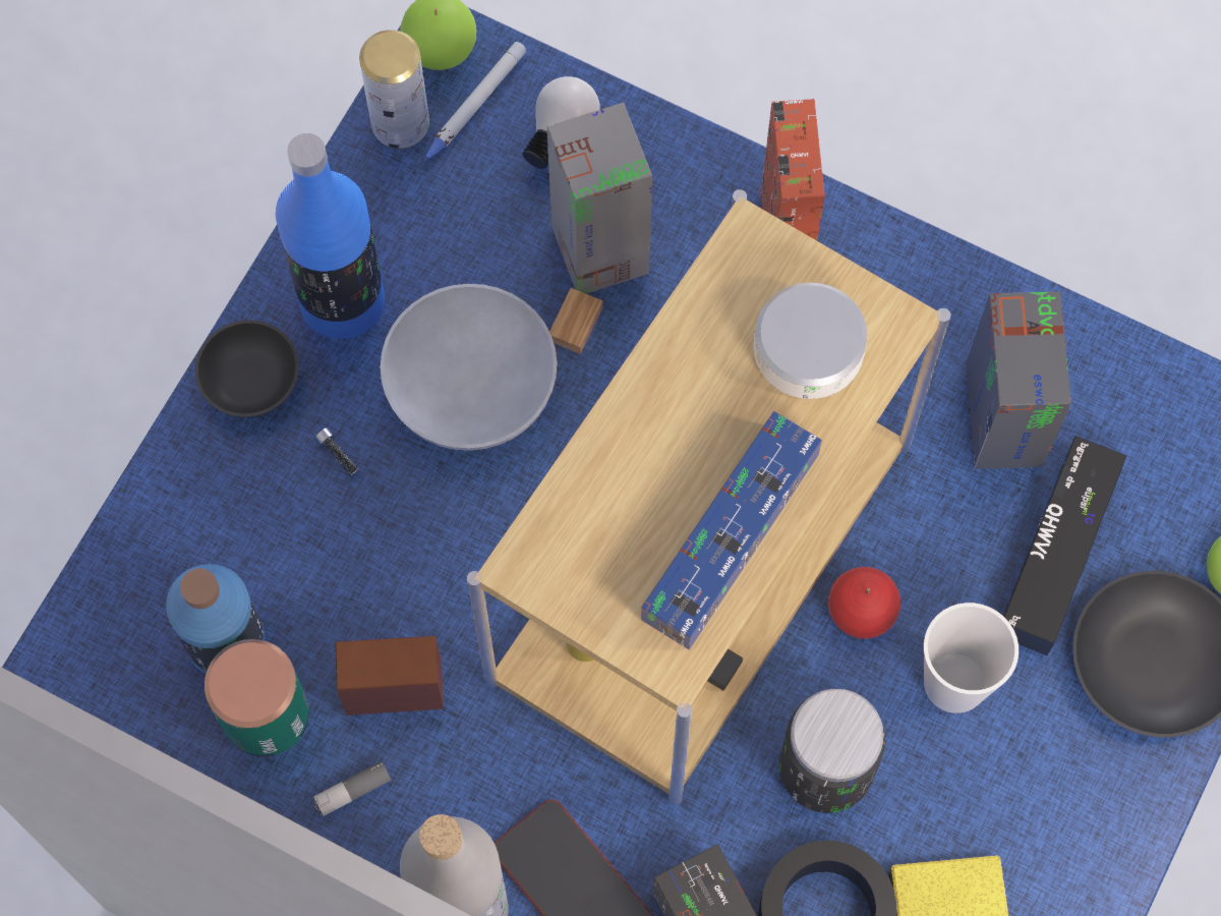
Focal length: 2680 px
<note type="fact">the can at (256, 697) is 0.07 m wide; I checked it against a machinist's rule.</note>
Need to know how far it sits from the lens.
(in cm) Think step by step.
True size ~ 7.0 cm (from the question)
Opposite edges: (216, 716), (298, 679)
Size in the image = sqrt((298 - 216)**2 + (716 - 679)**2) = 90 px
Depth = focal length * true size / size in the image = 2680 * 7.0 / 90 = 208.4 cm
